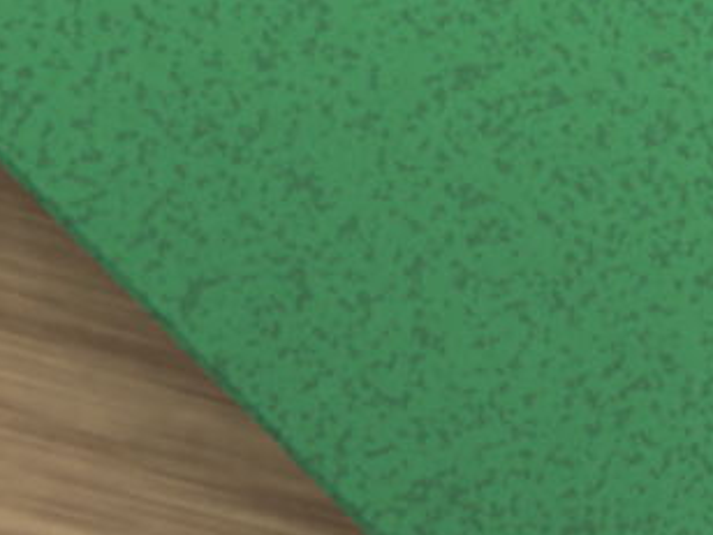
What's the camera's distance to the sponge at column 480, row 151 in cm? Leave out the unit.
12.4

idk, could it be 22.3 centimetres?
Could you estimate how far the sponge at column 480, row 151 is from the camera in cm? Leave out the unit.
12.4

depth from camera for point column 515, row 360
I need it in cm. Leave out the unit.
12.6

